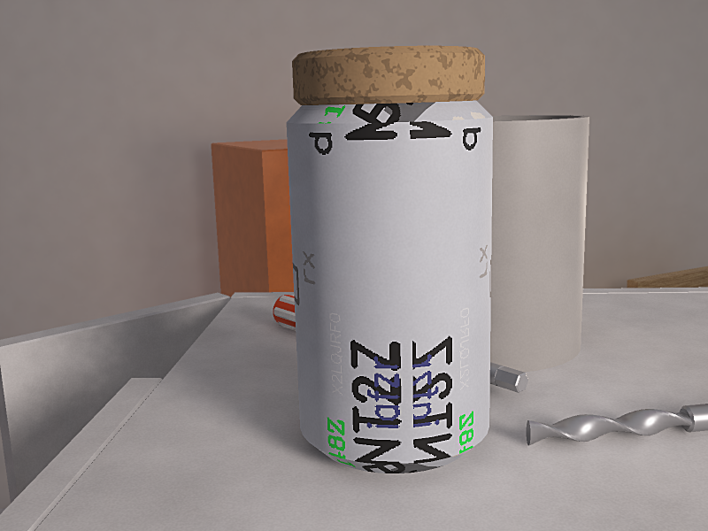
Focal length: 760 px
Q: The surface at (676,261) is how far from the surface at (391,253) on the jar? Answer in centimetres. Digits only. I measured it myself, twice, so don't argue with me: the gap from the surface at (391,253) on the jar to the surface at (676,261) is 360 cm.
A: 360
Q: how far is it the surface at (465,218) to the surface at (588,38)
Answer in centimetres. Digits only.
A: 324.4
